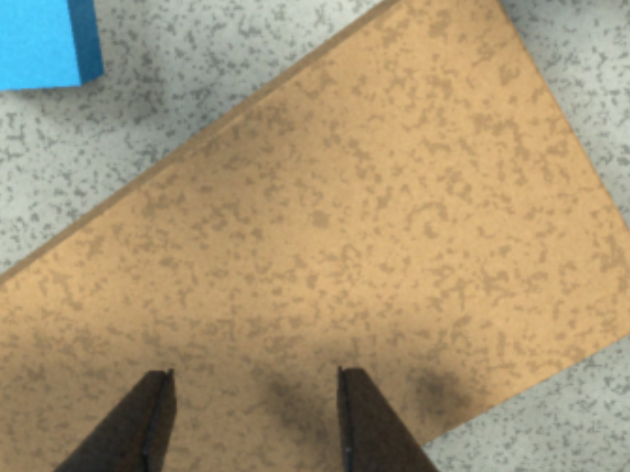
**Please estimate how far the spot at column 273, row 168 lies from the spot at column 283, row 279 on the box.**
Approximately 28 mm.

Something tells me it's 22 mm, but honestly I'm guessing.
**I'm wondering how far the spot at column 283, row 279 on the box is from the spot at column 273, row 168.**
Approximately 28 mm.

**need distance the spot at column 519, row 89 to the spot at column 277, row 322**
Approximately 80 mm.

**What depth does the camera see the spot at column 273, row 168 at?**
Approximately 165 mm.

